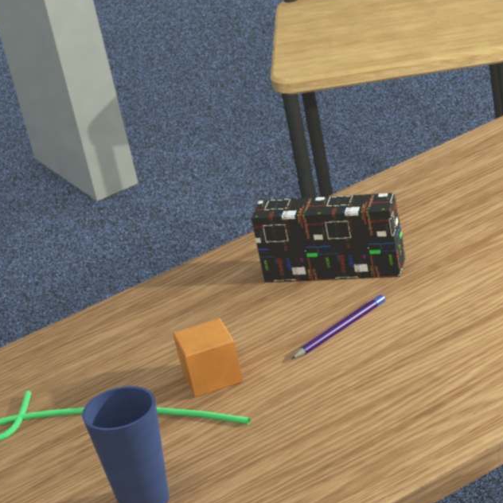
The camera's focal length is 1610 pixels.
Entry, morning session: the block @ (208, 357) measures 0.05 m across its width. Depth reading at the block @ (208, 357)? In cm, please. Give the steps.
Real size = 5.0 cm (as stated)
Endpoints: (181, 366), (235, 348)
Size in pixels = √((235 - 181)² + (366 - 348)²) = 57 px
Distance = focal length × real size / size in pixels = 1610 × 5.0 / 57 = 141.2 cm
